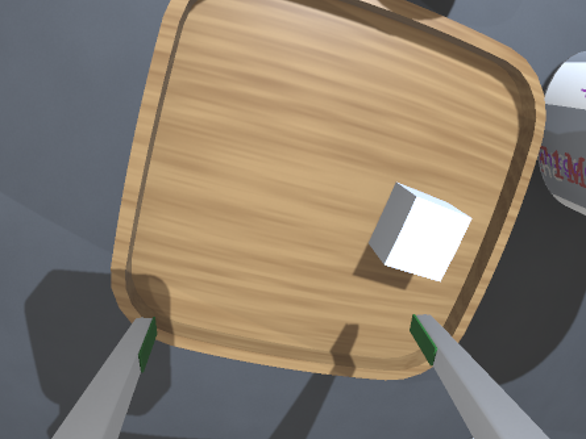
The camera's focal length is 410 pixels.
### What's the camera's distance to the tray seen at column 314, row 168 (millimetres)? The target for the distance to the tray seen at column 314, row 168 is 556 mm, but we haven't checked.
approx. 128 mm

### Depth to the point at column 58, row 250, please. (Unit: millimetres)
approx. 130 mm

